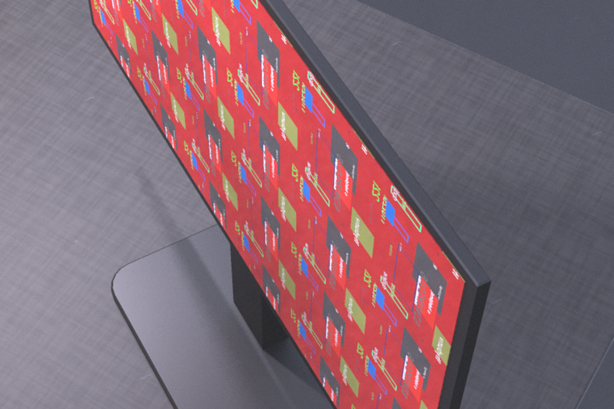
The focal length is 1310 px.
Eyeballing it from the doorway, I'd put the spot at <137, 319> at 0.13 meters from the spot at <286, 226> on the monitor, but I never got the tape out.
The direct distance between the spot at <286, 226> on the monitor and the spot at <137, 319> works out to 0.316 meters.
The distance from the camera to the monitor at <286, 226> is 0.878 meters.
